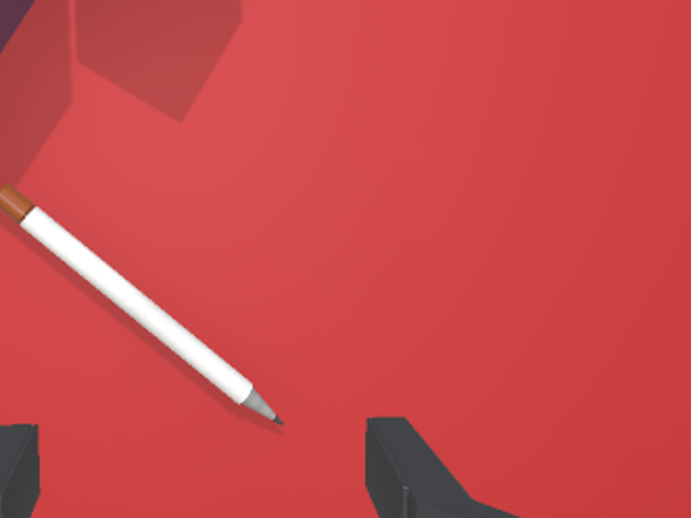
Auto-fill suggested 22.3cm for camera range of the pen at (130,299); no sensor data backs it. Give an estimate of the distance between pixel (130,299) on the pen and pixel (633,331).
15.9cm

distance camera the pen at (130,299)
17.9cm

